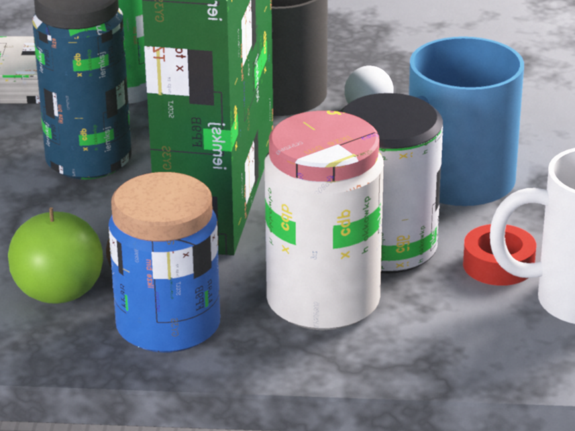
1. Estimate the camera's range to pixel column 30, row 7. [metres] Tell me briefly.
I'd say 1.64m.
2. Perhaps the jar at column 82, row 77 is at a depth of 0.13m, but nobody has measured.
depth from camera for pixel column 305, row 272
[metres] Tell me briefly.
Pixel column 305, row 272 sits about 1.18m away.
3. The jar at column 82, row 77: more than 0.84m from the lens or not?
Yes
